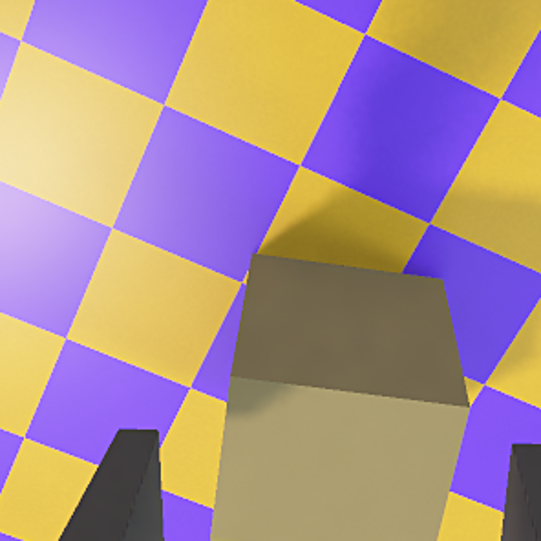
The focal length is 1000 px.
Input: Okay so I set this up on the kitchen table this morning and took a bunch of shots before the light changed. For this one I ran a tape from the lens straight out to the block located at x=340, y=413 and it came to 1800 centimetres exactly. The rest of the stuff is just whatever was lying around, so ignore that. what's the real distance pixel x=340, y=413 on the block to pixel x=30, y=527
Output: approximately 10 centimetres
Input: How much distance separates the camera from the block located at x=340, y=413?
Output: Roughly 15.4 centimetres. The 1800 centimetres figure must have the wrong number or unit.
